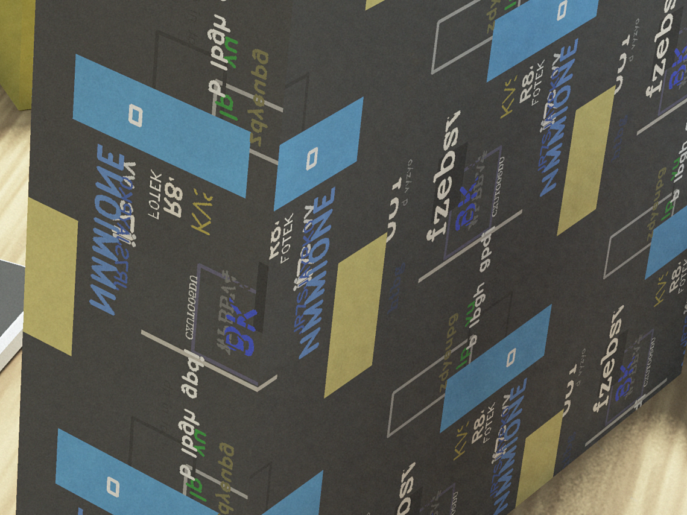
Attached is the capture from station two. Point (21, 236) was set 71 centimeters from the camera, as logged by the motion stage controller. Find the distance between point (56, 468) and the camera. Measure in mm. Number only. 556
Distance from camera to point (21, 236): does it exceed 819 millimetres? No.
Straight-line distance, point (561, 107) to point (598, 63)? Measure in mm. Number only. 13
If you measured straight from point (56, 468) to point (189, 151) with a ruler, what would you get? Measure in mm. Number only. 86
